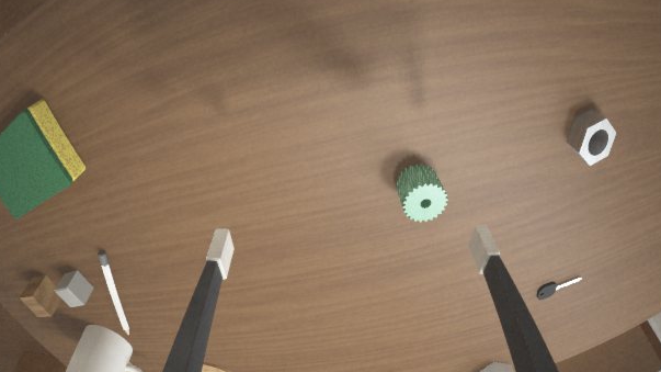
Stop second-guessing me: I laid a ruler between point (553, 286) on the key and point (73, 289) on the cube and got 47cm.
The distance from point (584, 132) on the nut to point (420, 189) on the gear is 12cm.
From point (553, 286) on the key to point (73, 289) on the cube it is 47cm.
